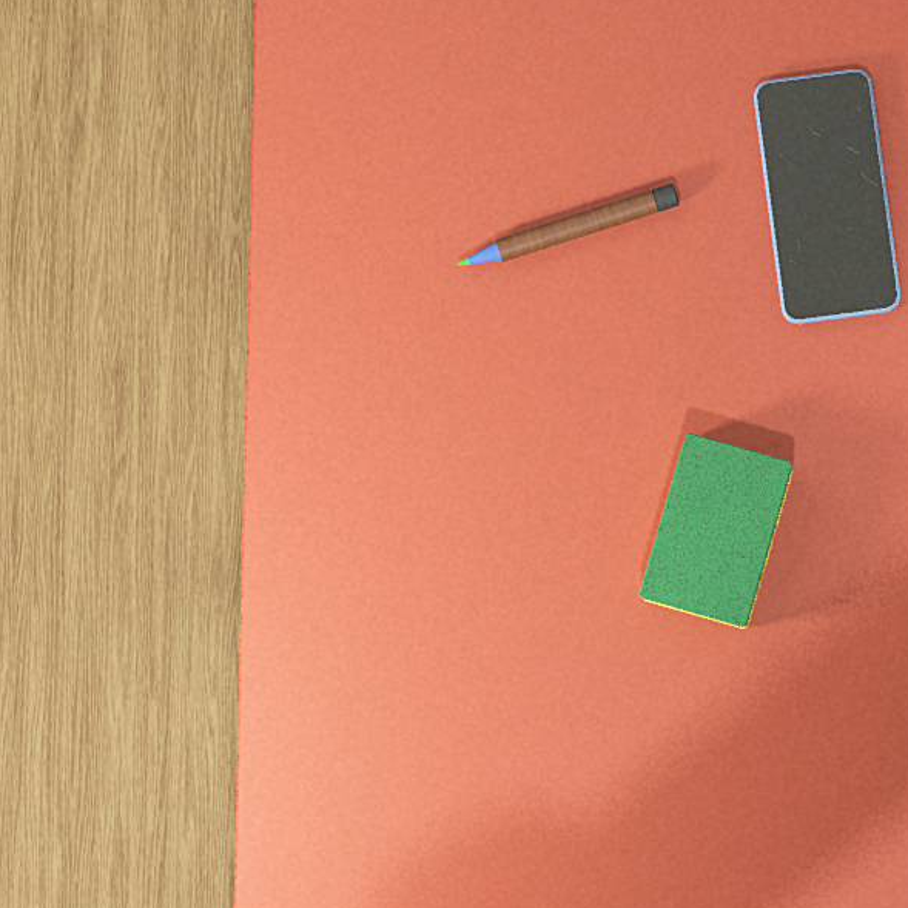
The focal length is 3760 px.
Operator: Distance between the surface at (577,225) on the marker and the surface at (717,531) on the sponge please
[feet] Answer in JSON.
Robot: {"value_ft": 0.7}
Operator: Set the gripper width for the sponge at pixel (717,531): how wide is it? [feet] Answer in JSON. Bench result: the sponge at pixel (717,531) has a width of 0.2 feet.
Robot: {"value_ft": 0.2}
